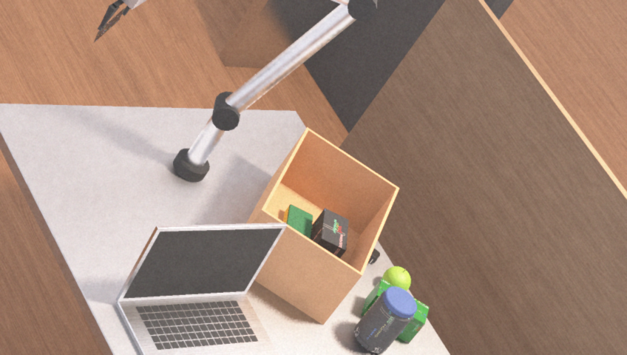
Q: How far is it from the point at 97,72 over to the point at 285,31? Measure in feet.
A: approximately 2.3 feet
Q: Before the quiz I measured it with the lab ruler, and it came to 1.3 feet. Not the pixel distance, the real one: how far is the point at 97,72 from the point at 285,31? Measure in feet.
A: 1.3 feet
